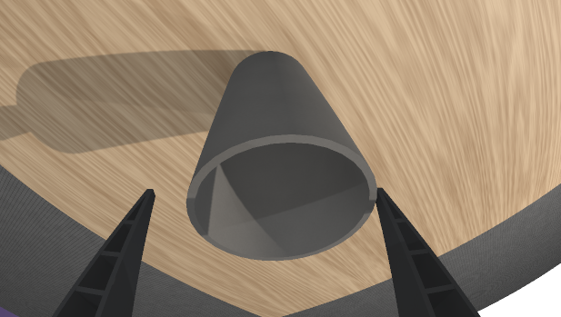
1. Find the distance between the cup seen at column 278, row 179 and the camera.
Roughly 16.5 centimetres.
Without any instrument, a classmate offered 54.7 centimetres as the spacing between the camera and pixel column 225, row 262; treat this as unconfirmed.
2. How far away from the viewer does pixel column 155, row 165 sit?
I'd say 21.9 centimetres.
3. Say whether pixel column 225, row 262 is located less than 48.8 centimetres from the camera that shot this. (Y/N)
Y
